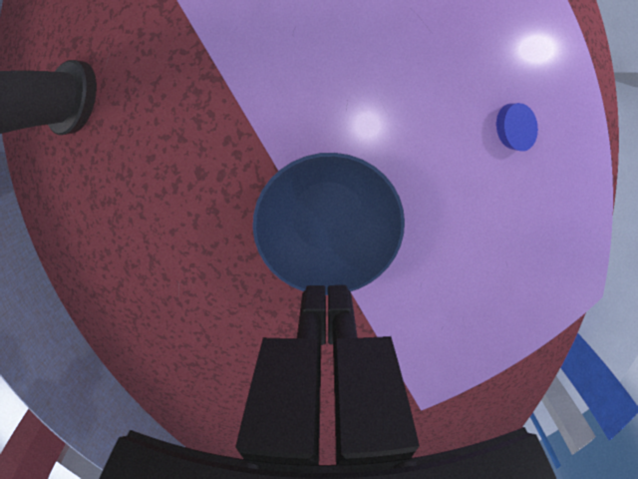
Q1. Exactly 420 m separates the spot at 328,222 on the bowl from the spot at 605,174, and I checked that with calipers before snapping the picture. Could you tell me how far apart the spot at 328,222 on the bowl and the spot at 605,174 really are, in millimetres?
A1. That 420 m doesn't fit this picture. I'd estimate 422 mm.

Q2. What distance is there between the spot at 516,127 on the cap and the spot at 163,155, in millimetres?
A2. I get 353 mm.

